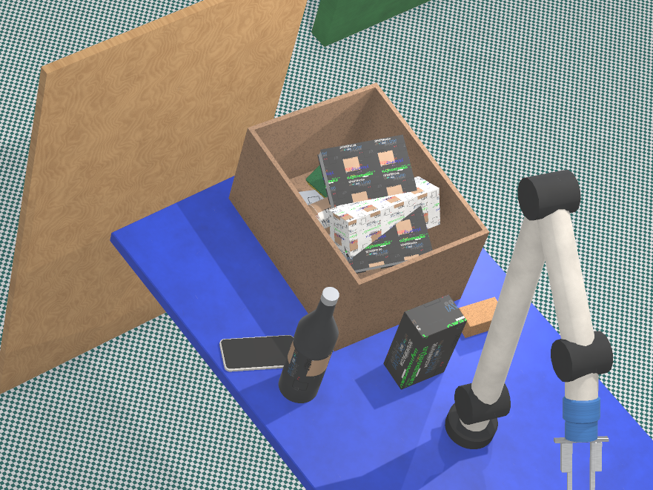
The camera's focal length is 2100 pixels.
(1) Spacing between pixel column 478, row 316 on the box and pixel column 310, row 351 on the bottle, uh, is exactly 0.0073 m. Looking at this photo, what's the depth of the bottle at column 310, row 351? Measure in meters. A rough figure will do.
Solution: 3.8 m
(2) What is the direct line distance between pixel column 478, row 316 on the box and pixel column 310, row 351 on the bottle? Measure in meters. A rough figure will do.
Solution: About 0.4 m, going by the photo. Is 0.0073 m a typo?
